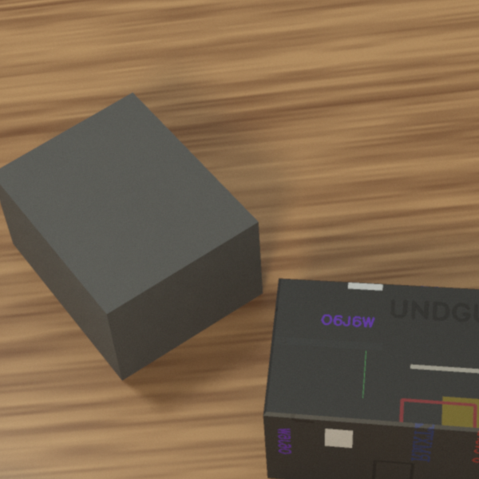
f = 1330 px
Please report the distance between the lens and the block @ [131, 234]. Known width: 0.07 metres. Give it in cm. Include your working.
Physical span = 7.0 cm, as given
Endpoints: (45, 284), (215, 178)
Apparent span = sqrt((215 - 45)^2 + (284 - 178)^2) = 200 px
Distance = focal length * physical span / apparent span = 1330 * 7.0 / 200 = 46.5 cm
